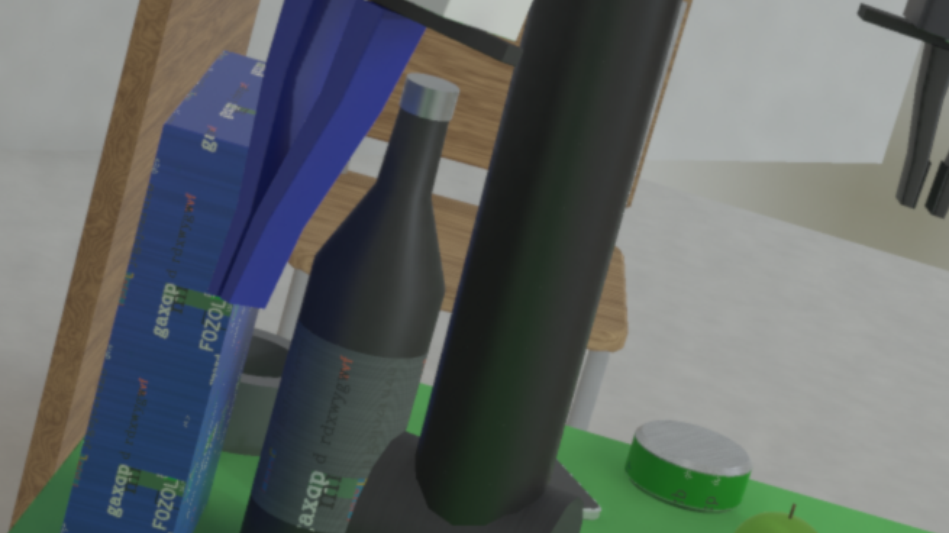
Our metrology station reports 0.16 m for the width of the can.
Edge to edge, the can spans 0.16 m.
